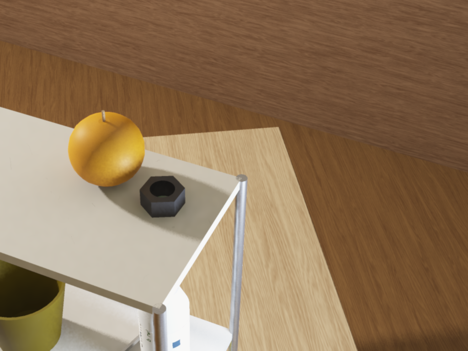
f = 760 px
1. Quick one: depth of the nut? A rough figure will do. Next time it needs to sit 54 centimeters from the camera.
Approximately 63 centimeters.
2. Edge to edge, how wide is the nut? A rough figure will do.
Approximately 4 centimeters.
